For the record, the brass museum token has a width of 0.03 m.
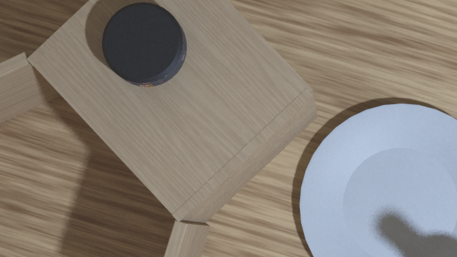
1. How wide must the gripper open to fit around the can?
Around 0.088 m, I'd say.
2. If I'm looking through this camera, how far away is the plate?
The depth is 1.261 m.
